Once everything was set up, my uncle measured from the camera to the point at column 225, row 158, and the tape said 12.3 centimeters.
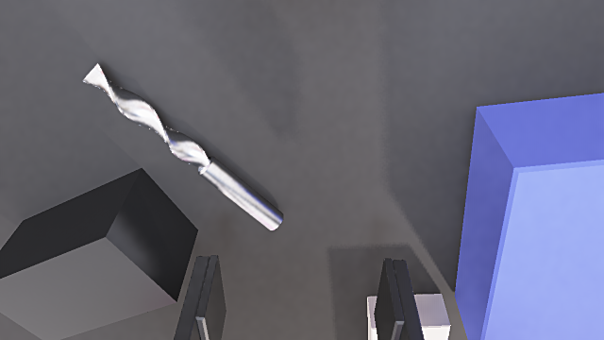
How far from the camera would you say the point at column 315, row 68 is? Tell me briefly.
The depth is 10.6 centimeters.
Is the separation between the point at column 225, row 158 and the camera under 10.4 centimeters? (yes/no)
no
